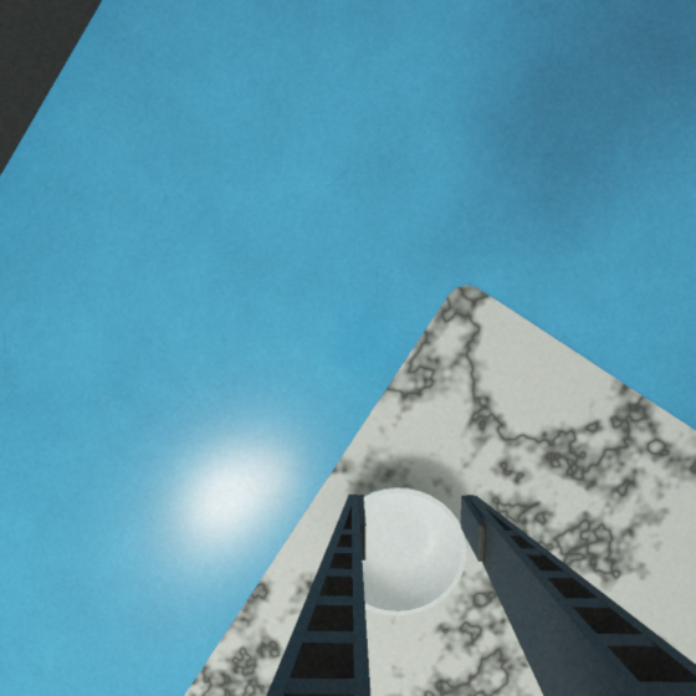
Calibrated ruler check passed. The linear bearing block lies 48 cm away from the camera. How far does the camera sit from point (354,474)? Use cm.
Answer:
25.3 centimetres
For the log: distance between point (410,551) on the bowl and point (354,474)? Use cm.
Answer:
6.3 centimetres
